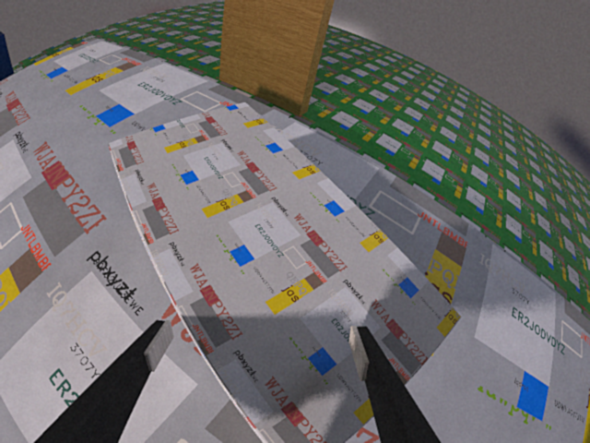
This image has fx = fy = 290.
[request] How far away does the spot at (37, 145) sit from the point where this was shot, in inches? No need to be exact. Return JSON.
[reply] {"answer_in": 11}
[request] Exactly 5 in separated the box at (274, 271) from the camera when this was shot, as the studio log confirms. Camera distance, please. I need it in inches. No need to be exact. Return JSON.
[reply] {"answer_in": 5}
